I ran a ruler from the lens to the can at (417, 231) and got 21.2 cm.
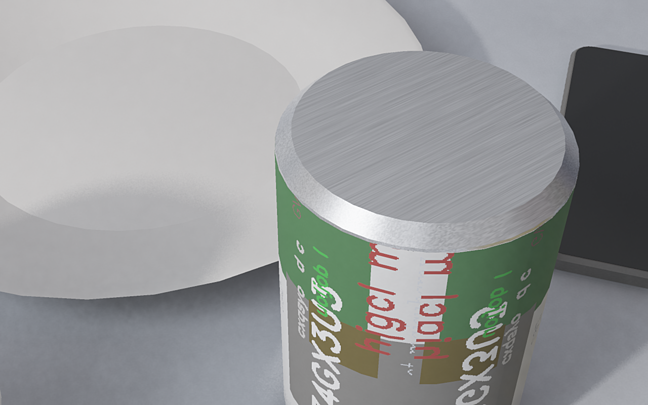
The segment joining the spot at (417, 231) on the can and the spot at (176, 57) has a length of 26.5 cm.
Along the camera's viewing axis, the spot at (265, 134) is 40.8 cm out.
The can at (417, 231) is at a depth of 21.2 cm.
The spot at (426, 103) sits 24.4 cm from the camera.
